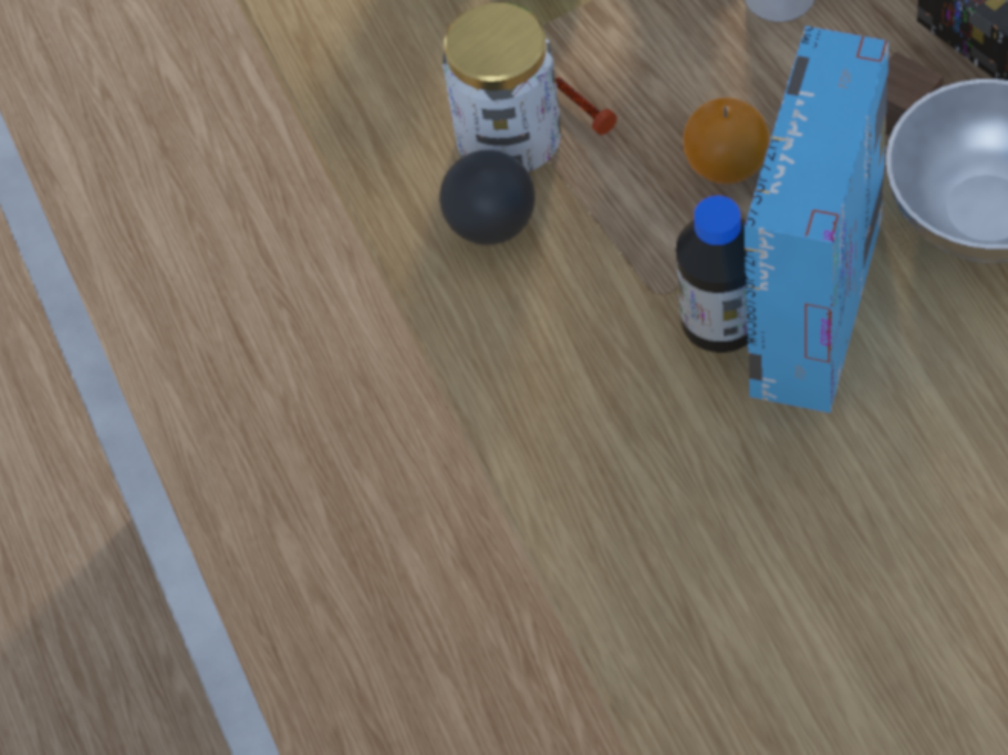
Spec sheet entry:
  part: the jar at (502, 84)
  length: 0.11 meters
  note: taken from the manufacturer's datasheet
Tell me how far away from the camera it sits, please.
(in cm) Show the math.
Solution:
Real size = 11.0 cm (from the question)
Edge pixels: (489, 3), (510, 155)
Size in the image = √((510 − 489)² + (155 − 3)²) = 153 px
Focal length ≈ 2600 px
Depth = focal length × real size / size in the image = 2600 × 11.0 / 153 = 186.9 cm
